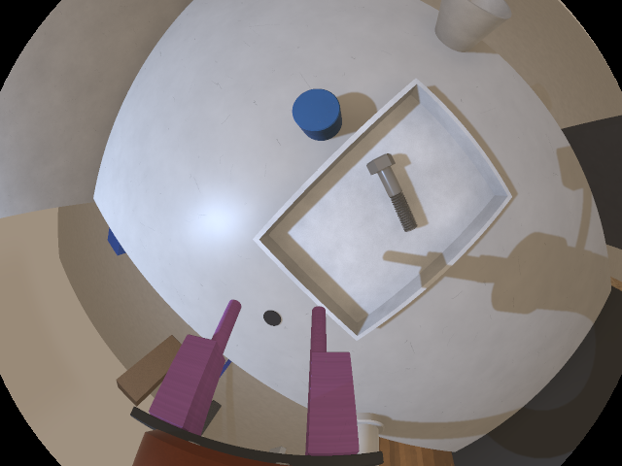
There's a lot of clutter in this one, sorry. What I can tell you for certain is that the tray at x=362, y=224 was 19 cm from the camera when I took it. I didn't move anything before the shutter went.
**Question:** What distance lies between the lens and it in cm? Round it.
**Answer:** 19 cm

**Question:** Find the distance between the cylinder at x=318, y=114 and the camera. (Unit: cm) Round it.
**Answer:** Approx. 15 cm

